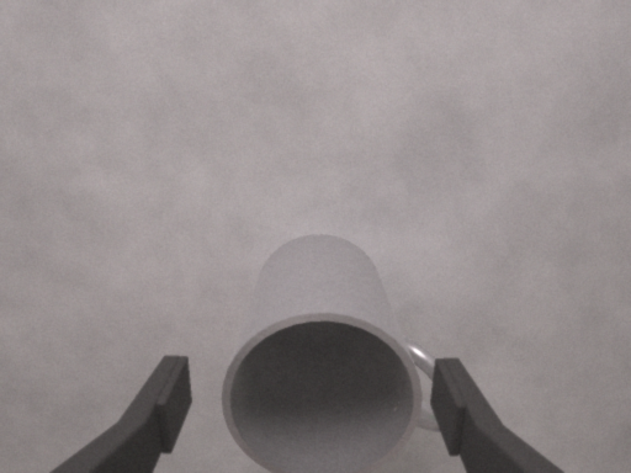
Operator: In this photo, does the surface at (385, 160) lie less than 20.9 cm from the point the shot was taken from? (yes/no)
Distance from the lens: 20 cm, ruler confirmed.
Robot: yes
